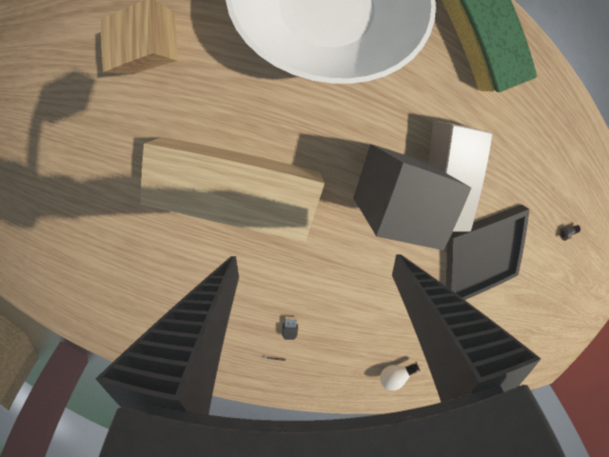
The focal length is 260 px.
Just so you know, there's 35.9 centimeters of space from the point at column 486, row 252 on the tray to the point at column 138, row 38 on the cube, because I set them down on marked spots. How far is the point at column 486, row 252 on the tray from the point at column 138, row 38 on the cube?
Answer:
35.9 centimeters.
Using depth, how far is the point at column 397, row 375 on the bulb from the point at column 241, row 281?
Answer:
Approx. 23.8 centimeters.
